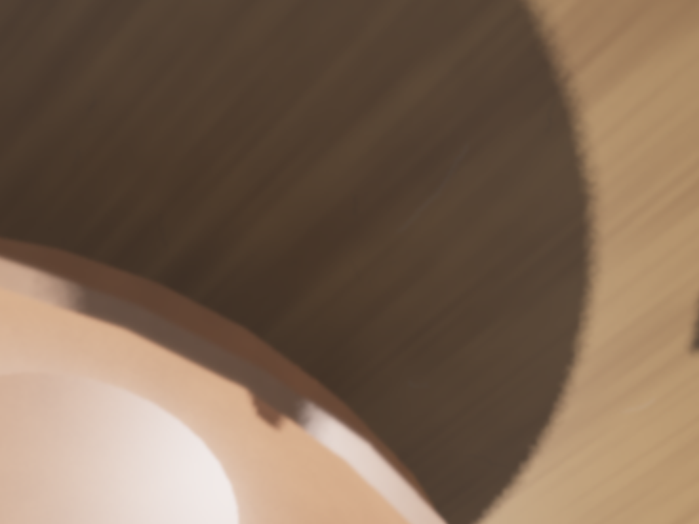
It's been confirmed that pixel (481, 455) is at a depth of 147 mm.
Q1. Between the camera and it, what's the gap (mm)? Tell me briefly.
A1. 147 mm.

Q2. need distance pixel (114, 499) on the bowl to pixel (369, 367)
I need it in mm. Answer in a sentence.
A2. I get 58 mm.

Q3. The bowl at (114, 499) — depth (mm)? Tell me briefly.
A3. Depth: 148 mm.

